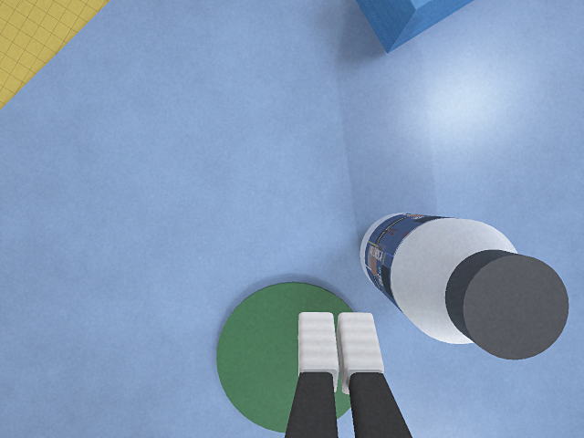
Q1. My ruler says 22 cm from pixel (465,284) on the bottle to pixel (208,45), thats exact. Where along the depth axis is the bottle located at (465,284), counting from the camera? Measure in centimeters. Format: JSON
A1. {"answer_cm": 13.3}

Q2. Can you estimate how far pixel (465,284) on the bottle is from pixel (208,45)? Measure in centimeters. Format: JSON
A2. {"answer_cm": 22}

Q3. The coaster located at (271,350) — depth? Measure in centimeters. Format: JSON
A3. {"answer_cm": 26.6}

